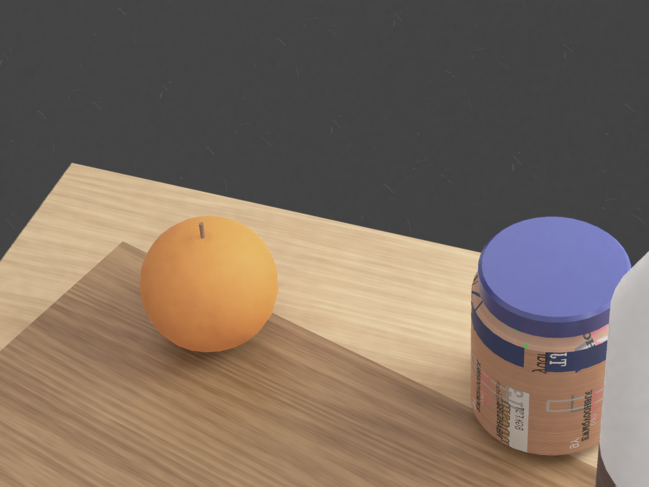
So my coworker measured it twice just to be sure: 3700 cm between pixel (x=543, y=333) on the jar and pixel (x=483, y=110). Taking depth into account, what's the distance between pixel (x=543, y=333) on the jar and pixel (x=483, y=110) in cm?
3700 cm can't be right. It looks like about 171.6 cm.
